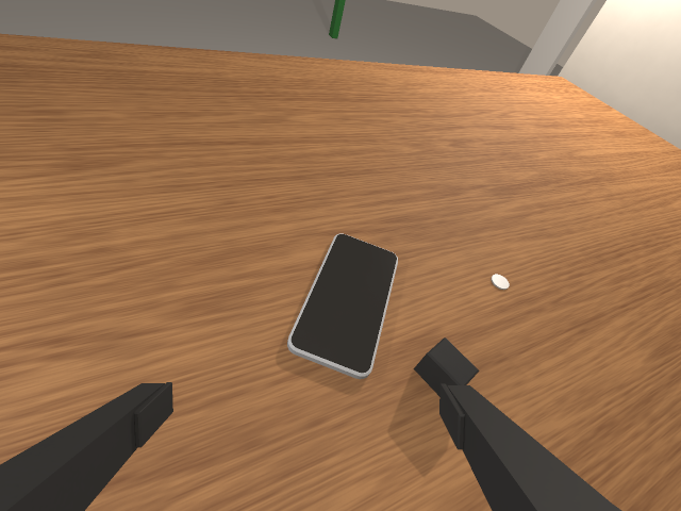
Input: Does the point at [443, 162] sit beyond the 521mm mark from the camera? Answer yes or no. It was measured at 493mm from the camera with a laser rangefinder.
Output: no
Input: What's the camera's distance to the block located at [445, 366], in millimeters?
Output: 244mm
